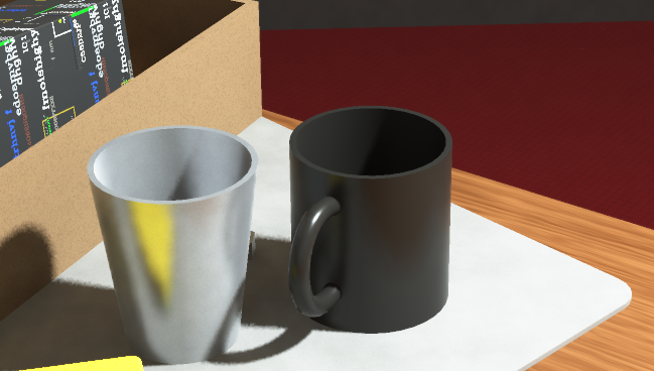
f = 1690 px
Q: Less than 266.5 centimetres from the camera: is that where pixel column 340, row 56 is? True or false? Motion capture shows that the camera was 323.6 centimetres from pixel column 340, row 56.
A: false
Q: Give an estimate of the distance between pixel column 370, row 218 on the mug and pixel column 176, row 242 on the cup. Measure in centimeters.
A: 9.4 centimetres
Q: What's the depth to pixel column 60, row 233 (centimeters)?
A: 86.6 centimetres
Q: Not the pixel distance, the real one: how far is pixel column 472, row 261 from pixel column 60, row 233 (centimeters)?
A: 21.3 centimetres
